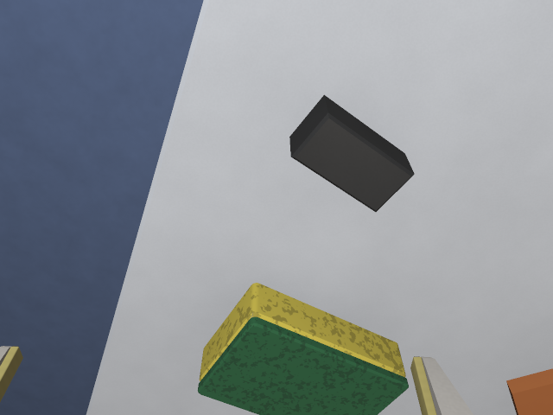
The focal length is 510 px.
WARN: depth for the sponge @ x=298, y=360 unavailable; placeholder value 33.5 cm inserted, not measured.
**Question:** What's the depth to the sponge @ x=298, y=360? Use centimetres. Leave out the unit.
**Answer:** 25.5

